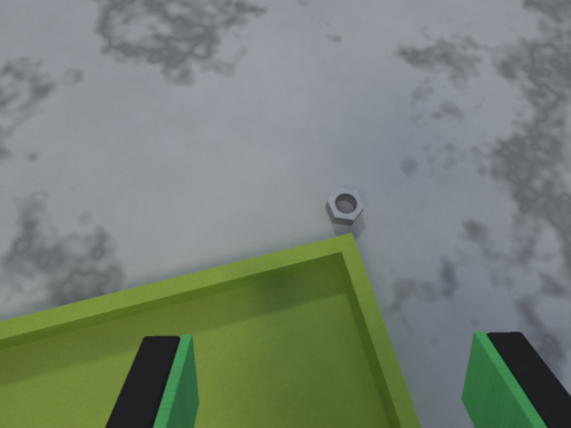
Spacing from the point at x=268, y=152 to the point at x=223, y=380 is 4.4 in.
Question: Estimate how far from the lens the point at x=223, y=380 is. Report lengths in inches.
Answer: The camera is 7.4 in from the point at x=223, y=380.

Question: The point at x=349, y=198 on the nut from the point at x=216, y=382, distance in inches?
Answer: 4 in

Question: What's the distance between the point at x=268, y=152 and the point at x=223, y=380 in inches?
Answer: Straight line: 4.4 in.

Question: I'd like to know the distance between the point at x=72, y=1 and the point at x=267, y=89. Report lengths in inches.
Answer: 5.1 in

